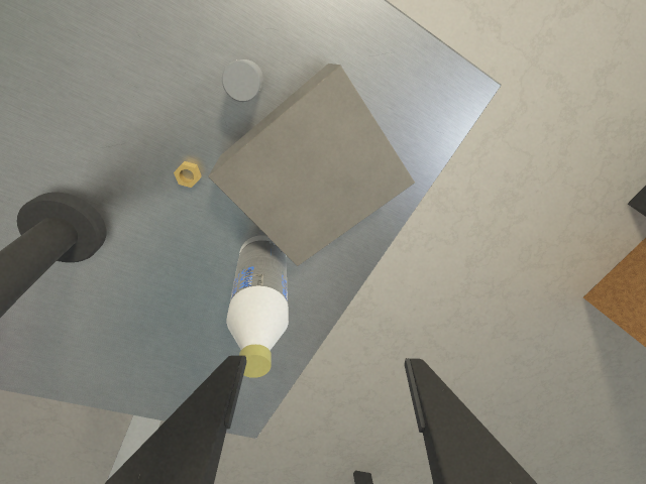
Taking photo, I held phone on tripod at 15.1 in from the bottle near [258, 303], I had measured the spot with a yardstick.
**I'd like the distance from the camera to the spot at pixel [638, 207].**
64.1 in

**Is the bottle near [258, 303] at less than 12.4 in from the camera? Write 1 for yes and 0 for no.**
0

